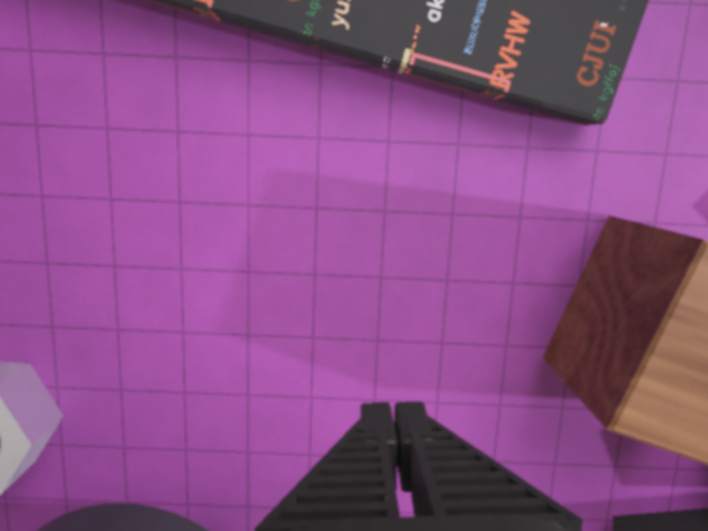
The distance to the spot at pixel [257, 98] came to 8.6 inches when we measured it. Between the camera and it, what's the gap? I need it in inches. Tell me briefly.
The depth is 8.6 inches.

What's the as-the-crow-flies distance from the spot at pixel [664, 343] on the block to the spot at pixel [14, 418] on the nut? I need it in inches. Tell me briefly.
I get 9.4 inches.

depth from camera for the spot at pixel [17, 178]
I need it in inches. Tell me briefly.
The camera is 8.9 inches from the spot at pixel [17, 178].

